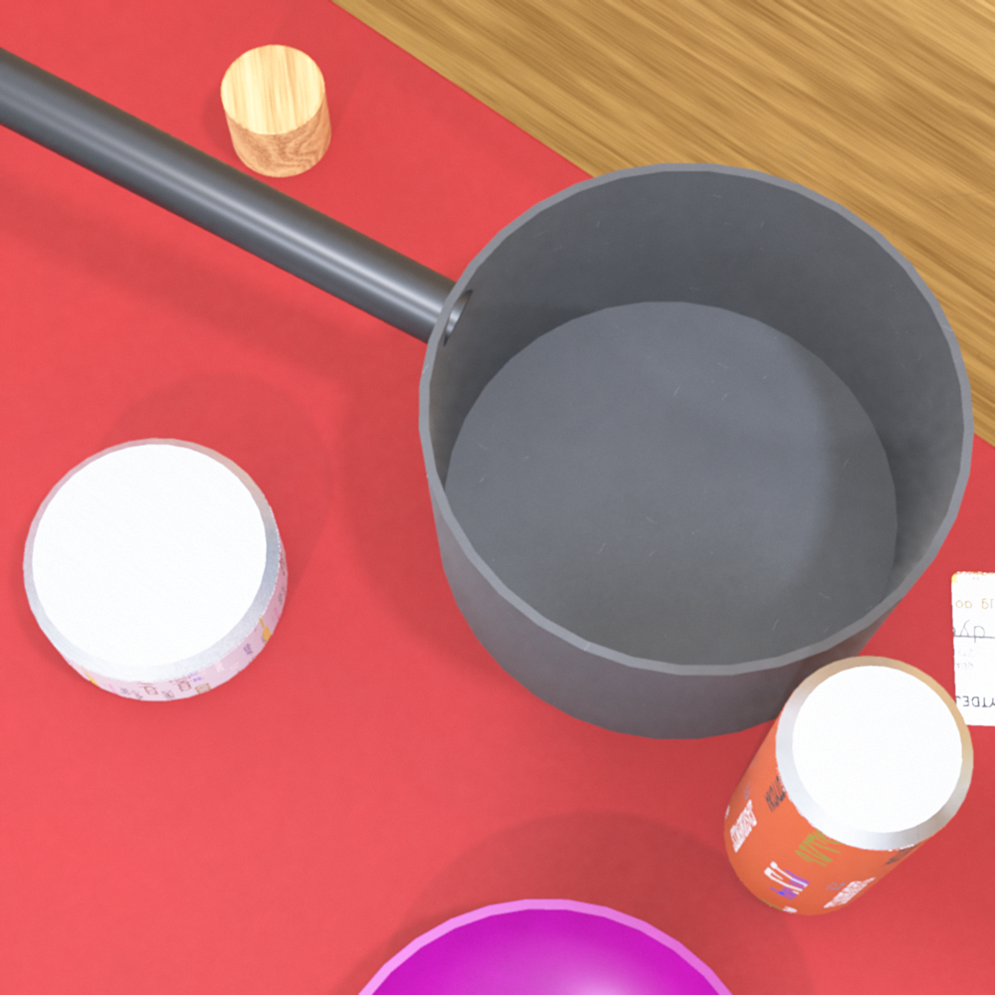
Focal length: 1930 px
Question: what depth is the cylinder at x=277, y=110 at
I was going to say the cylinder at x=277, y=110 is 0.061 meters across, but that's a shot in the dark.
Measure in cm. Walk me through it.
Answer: Physical size ≈ 3.6 cm
Opposite edges: (228, 123), (325, 98)
Size in pixels = √((325 - 228)² + (123 - 98)²) = 100 px
Depth = focal length × physical size / size in pixels = 1930 × 3.6 / 100 = 69.5 cm
